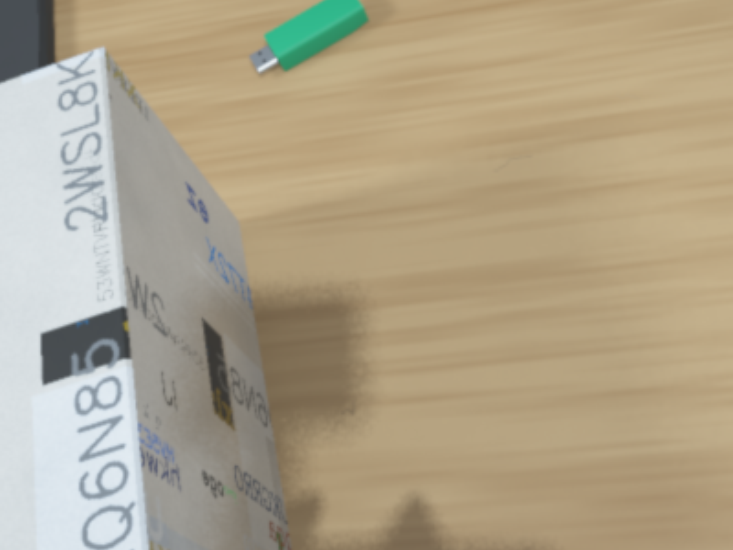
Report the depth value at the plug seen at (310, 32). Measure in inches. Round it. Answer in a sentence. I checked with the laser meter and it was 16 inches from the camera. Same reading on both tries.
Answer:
The stated value is 16 inches.
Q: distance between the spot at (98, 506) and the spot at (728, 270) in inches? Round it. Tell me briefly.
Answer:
Straight line: 8 inches.
